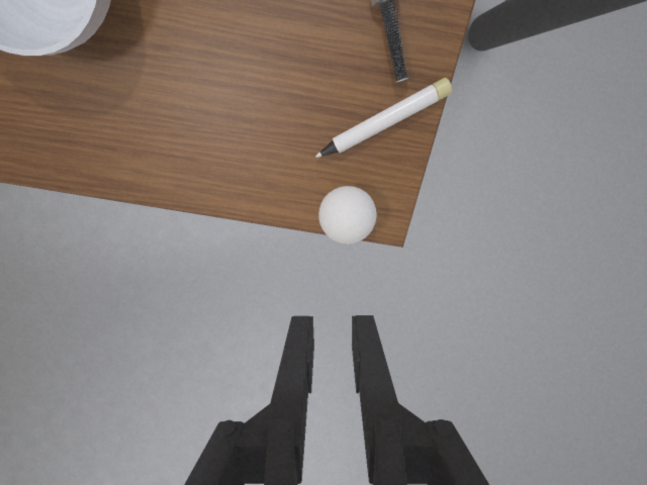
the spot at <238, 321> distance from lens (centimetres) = 131
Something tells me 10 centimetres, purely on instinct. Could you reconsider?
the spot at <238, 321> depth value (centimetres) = 131
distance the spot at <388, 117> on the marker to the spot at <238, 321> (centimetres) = 123
